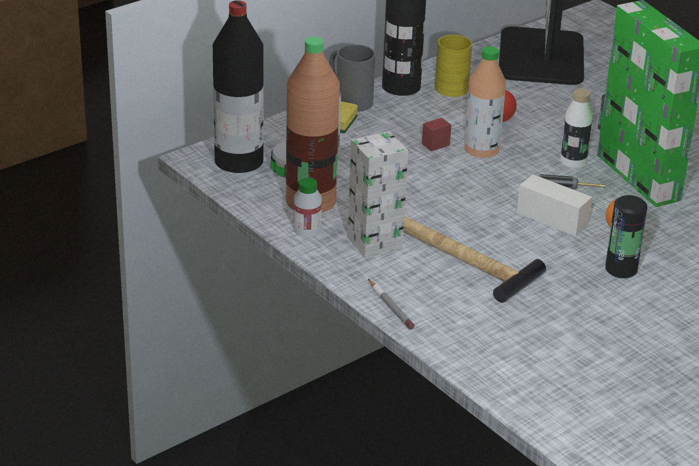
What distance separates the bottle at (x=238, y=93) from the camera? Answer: Approximately 2.85 metres.
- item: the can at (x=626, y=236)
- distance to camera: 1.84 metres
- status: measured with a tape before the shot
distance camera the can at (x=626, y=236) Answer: From what you told me, 1.84 metres.
